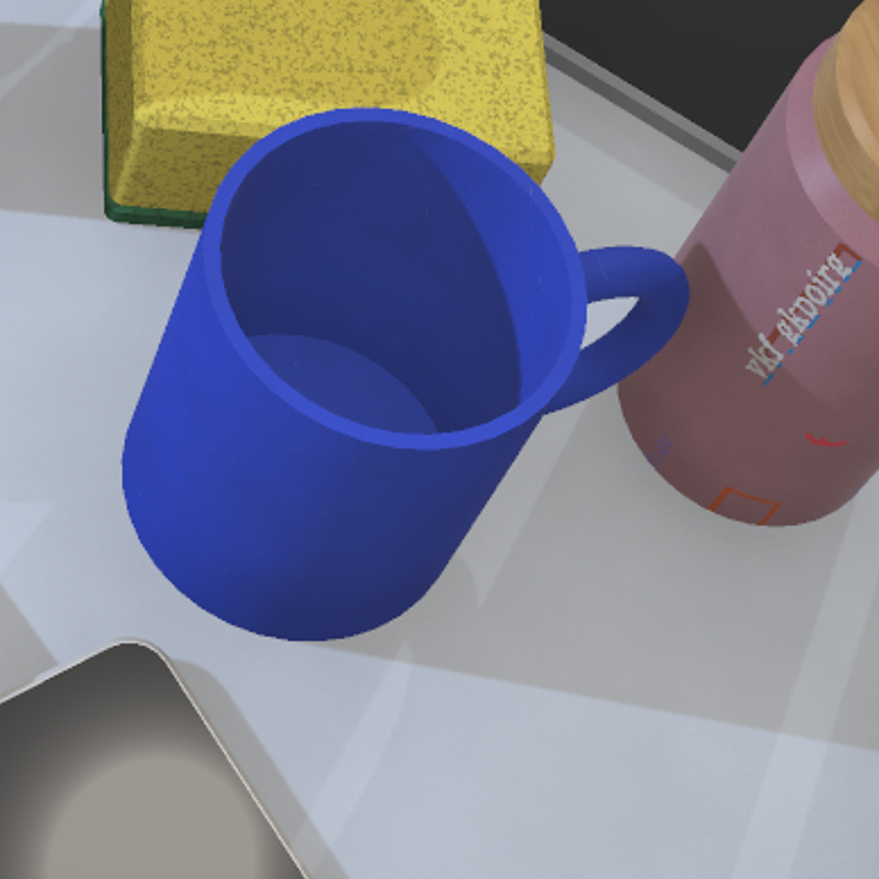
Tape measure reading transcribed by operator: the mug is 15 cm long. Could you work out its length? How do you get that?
Real span ≈ 15.0 cm, as given
Answer: 15.0 cm
